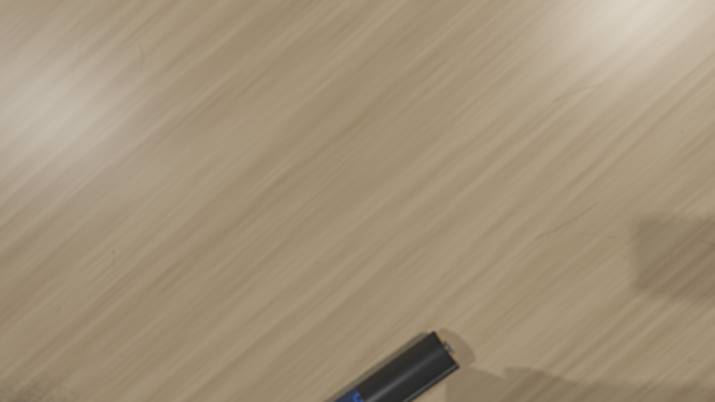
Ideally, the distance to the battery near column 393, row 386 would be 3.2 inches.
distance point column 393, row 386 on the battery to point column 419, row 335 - 0.8 inches
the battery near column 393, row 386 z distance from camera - 6.5 inches
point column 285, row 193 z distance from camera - 6.9 inches
